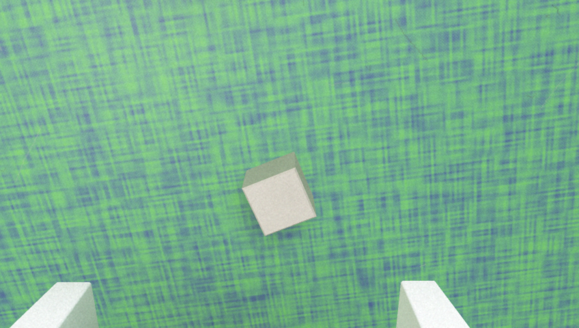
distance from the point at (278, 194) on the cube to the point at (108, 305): 14.4 cm
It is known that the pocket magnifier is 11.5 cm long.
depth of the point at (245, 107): 22.7 cm
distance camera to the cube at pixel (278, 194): 21.2 cm
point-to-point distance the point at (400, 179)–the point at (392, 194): 1 cm
